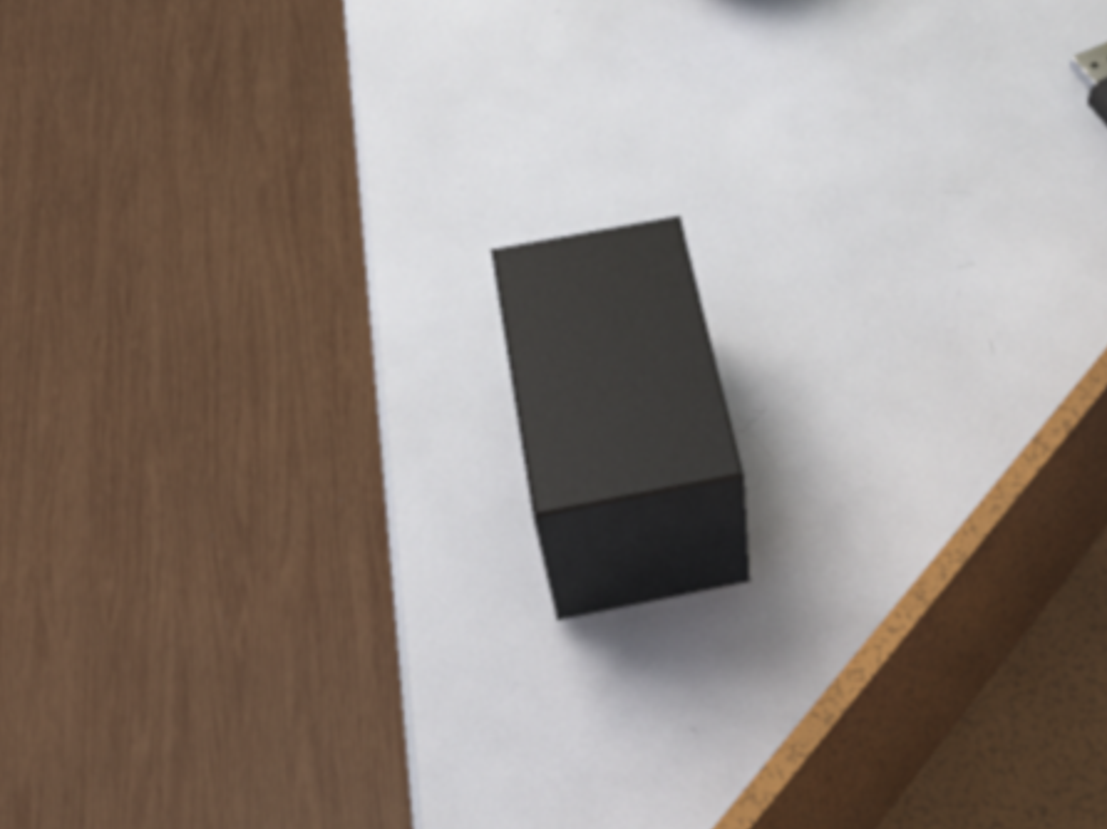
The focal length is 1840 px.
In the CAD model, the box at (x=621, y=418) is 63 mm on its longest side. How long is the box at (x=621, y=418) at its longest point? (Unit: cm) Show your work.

True size = 6.3 cm (given)
So the length is 6.3 cm.
